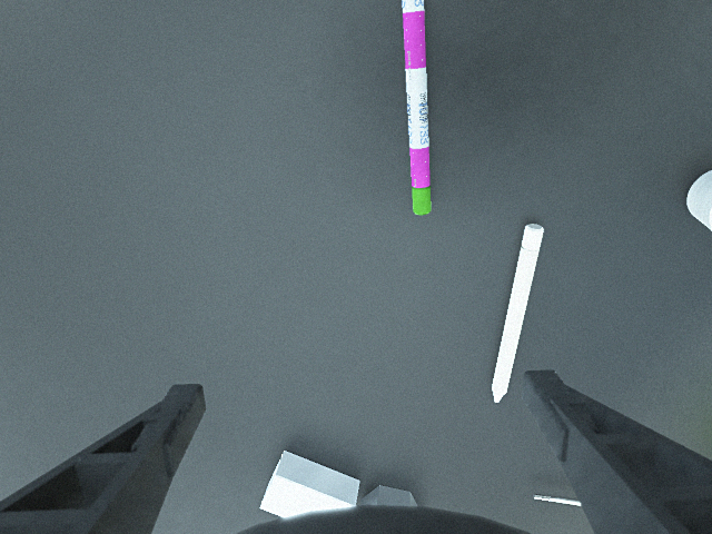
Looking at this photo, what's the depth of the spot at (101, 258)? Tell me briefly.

The spot at (101, 258) sits 296 millimeters from the camera.

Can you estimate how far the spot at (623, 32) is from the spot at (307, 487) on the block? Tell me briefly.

Straight-line distance, the spot at (307, 487) on the block to the spot at (623, 32): 313 millimeters.

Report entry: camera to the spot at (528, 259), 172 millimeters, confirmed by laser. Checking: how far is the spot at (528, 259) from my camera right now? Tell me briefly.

The z-distance from the camera to the spot at (528, 259) is 172 millimeters.

